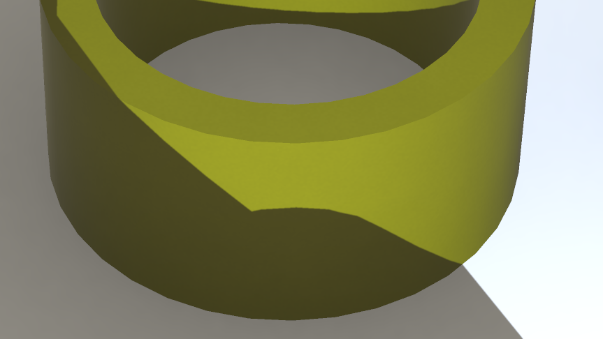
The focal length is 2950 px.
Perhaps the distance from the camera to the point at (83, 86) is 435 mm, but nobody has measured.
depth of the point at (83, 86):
555 mm
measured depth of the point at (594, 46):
630 mm
